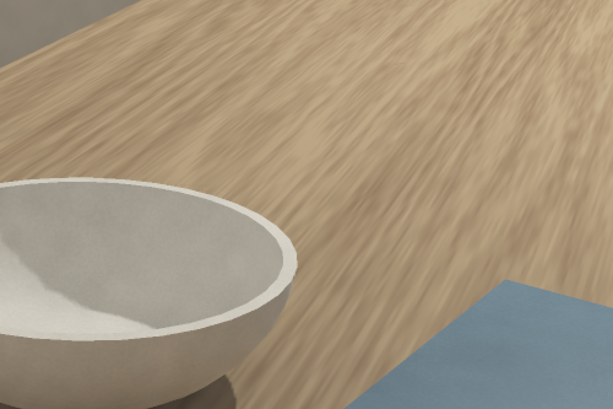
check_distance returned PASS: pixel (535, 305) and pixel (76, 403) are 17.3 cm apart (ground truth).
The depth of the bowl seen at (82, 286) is 43.8 cm.
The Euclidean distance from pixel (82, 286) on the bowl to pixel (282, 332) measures 6.5 cm.
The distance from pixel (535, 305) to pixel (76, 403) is 17.3 cm.
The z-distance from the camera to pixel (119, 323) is 42.5 cm.
